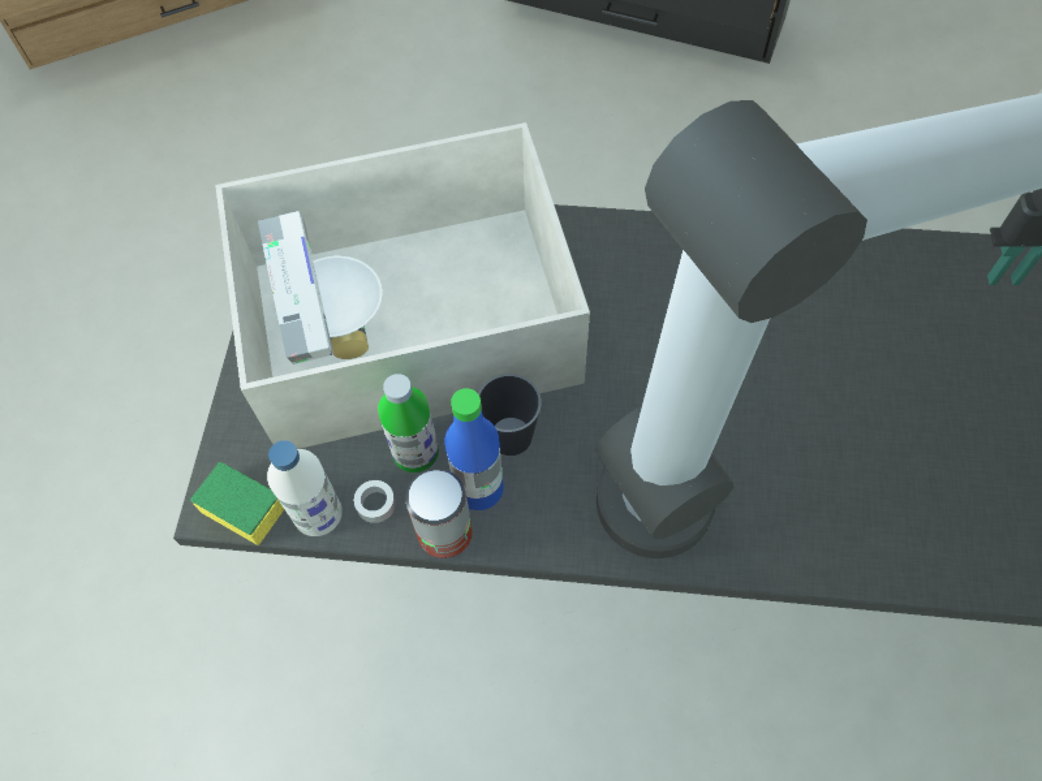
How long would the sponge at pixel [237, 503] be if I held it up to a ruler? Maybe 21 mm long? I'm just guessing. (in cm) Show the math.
Depth: about 114.6 cm
Endpoints: (203, 482), (273, 522)
Apparent size = sqrt((273 - 203)^2 + (522 - 482)^2) = 81 px
Focal length: about 960 px
Physical size = depth * apparent size / focal length = 114.6 * 81 / 960 = 9.7 cm
